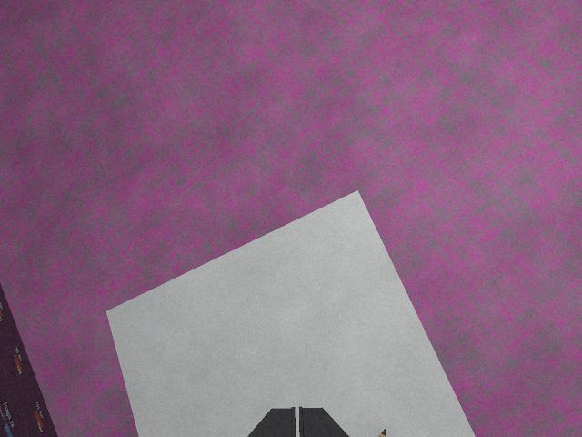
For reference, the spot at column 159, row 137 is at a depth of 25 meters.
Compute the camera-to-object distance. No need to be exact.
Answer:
Roughly 0.43 meters. The 25 meters figure must have the wrong number or unit.
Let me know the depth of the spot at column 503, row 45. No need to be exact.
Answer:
0.35 meters
